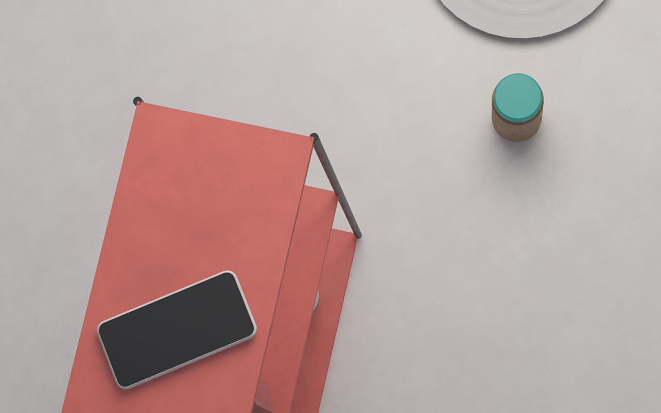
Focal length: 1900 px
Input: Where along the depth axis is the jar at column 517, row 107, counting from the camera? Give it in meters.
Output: 2.32 m
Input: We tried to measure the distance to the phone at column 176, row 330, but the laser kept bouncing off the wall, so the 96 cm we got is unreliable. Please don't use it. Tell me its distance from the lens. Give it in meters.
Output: 1.8 m
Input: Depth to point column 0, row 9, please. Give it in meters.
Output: 2.53 m
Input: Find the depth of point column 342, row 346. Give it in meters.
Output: 2.41 m
